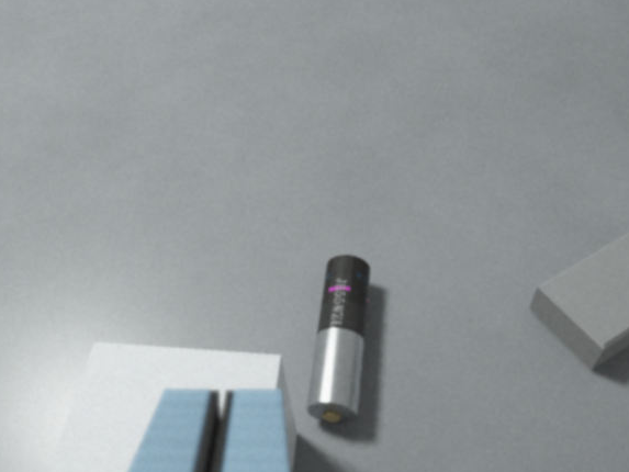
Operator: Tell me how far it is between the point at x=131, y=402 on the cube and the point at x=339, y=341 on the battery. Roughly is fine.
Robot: 6 centimeters
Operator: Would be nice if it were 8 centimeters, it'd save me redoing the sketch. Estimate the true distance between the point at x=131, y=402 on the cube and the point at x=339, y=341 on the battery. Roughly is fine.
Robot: 6 centimeters
